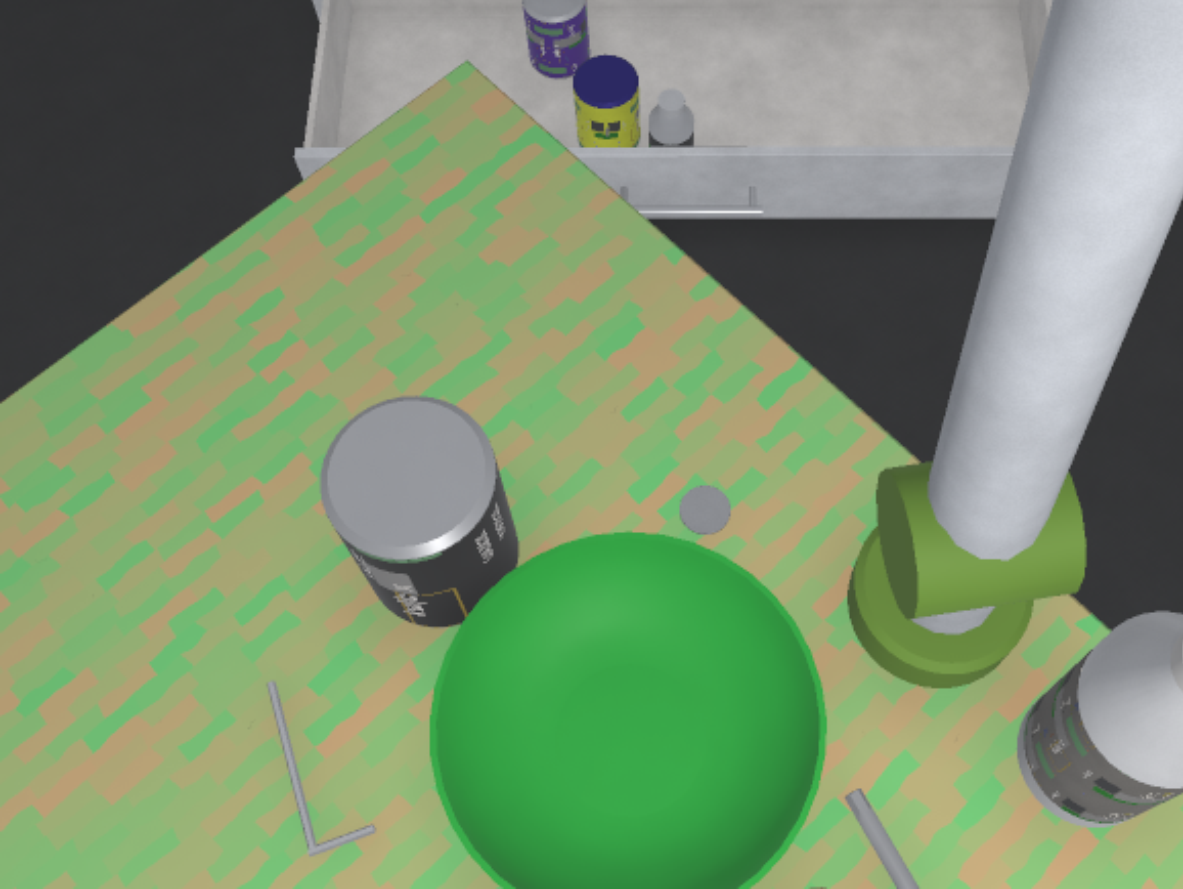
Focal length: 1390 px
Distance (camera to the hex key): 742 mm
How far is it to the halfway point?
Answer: That comes to 371 mm.
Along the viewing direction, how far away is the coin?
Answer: The camera is 809 mm from the coin.
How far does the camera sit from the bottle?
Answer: 597 mm.
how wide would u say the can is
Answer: 81 mm
